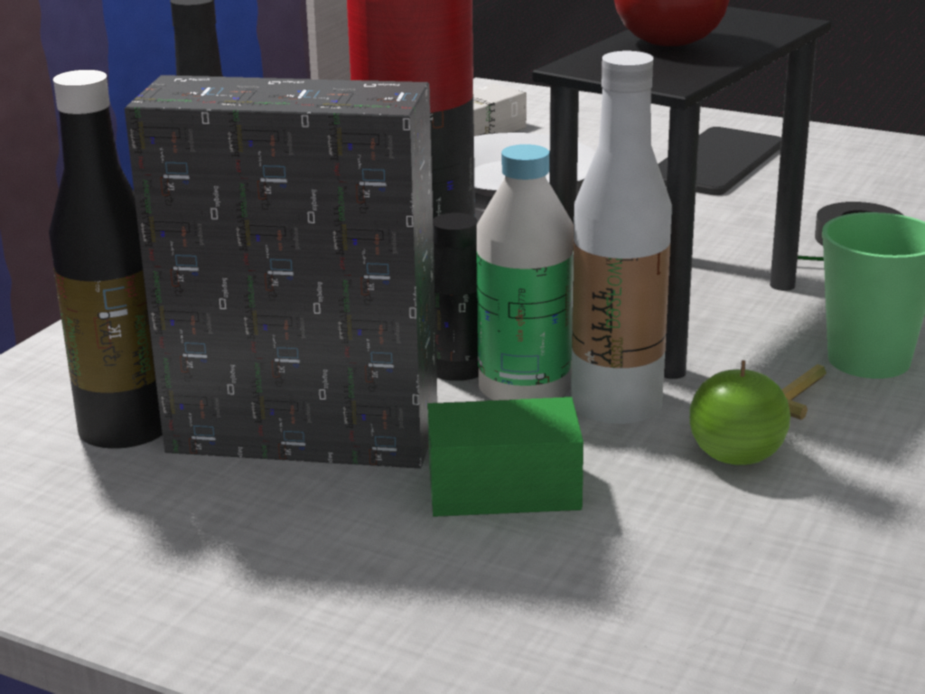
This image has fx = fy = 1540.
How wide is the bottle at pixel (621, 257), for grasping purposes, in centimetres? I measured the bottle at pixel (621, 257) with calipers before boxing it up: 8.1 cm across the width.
8.1 cm
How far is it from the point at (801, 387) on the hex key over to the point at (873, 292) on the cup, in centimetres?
10.7 cm
